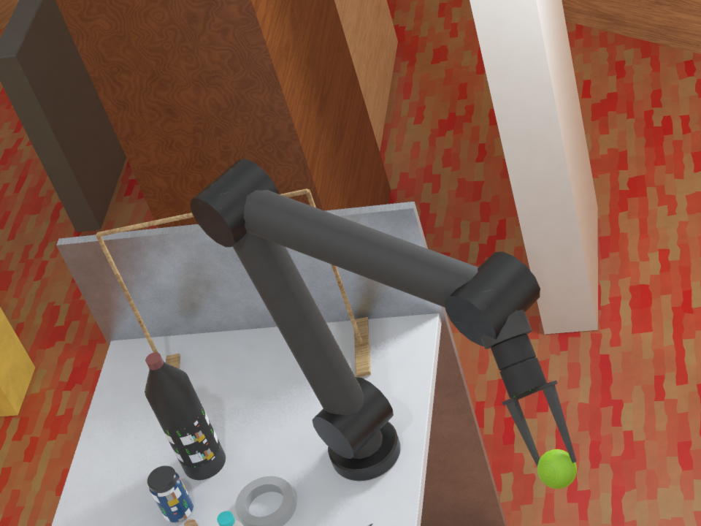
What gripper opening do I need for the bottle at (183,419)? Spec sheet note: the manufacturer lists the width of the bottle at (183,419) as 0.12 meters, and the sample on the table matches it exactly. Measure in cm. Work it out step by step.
Real span = 12.0 cm (given)
There's nothing to calculate: the width is 12.0 cm.
